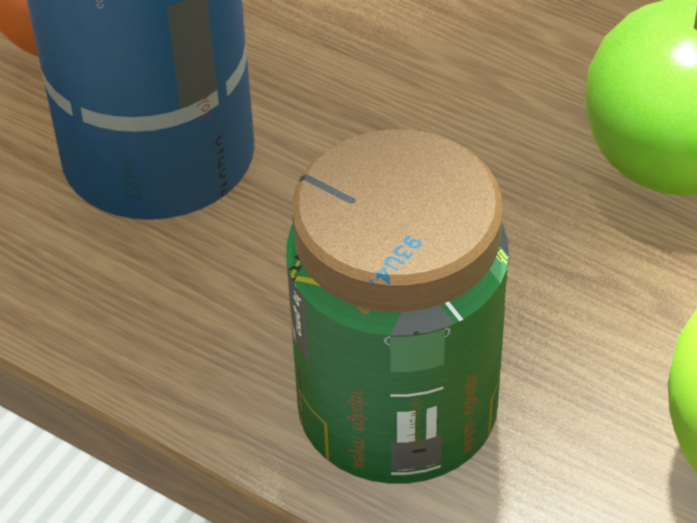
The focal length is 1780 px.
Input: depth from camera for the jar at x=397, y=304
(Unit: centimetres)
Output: 47
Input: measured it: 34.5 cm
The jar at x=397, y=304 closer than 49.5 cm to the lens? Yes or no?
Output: Yes
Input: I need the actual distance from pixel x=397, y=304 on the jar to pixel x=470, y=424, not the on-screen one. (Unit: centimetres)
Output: 4.9
